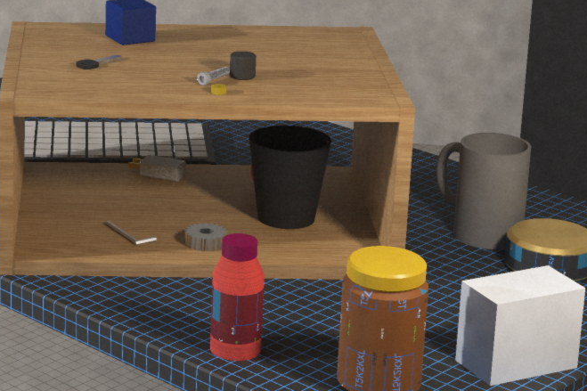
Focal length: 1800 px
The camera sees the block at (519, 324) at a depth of 1.48 metres.
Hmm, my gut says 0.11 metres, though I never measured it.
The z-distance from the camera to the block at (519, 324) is 1.48 metres.
